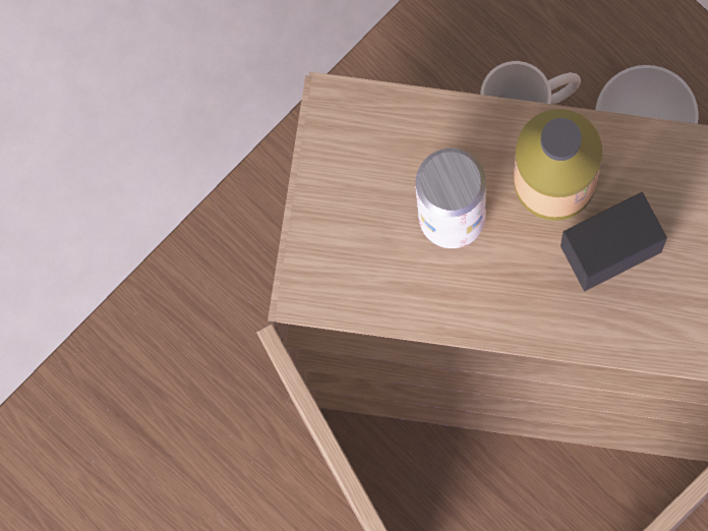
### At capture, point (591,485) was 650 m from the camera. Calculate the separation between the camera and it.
650 m can't be right. It looks like about 2.6 m.

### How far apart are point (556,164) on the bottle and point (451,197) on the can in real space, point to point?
0.08 m

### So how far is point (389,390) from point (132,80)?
1.28 m

